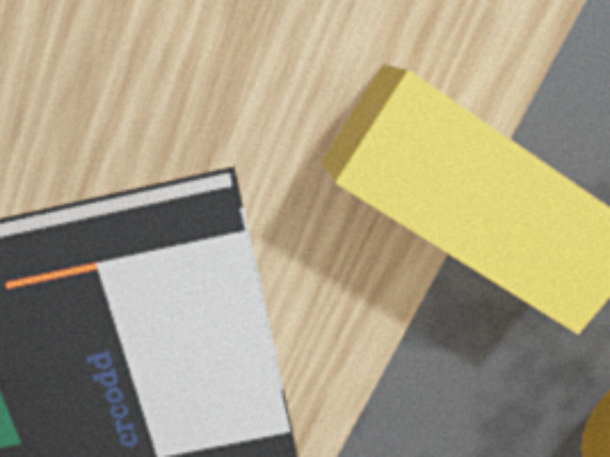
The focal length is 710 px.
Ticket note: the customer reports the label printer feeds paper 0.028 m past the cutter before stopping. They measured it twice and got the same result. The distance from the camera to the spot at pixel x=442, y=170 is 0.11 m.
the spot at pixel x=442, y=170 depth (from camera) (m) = 0.11
